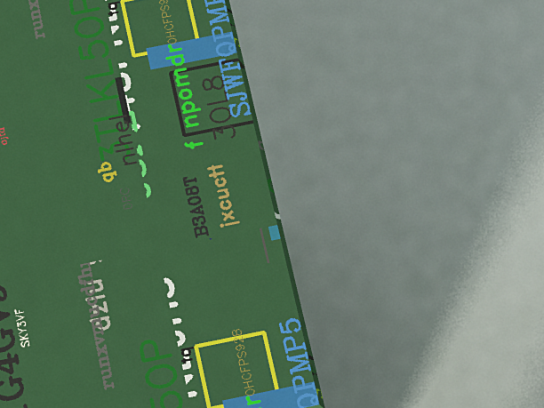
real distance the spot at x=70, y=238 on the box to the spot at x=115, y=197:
1 cm
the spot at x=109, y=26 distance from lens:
36 cm
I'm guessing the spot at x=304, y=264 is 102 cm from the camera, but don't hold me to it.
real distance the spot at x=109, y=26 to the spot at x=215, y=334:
6 cm
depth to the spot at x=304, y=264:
51 cm
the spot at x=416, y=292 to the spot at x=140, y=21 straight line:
16 cm
